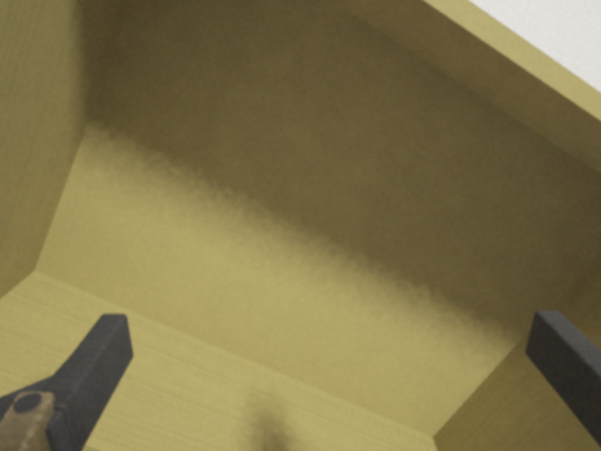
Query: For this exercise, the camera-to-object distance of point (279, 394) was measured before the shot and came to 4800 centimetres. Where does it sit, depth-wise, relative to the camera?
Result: 4800 centimetres can't be right. It looks like about 25 centimetres.
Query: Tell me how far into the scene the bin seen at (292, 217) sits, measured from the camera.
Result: 22.6 centimetres
